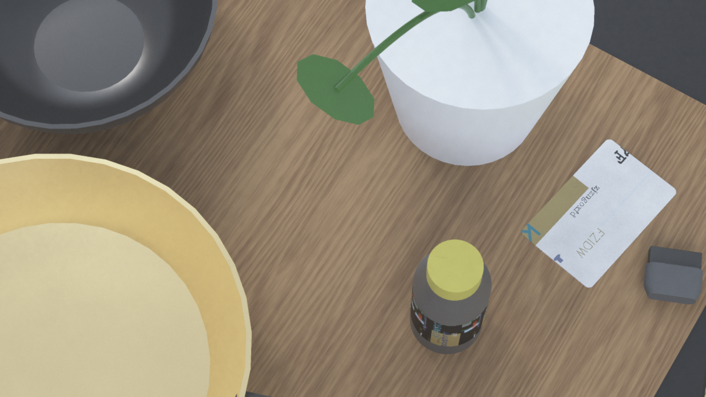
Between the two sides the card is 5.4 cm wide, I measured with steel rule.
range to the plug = 83.7 cm
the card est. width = 5.4 cm
